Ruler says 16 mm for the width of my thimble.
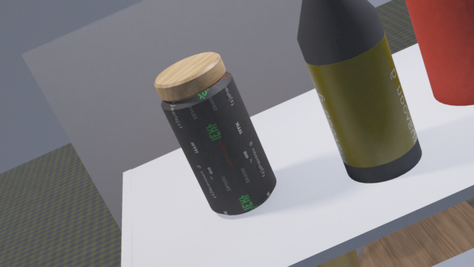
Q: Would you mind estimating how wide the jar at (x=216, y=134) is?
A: roughly 59 mm
